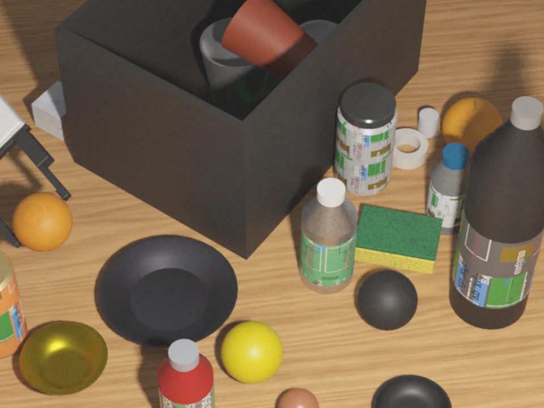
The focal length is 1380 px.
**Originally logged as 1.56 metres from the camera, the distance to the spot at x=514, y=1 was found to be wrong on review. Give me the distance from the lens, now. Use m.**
The z-distance from the camera to the spot at x=514, y=1 is 1.88 metres.

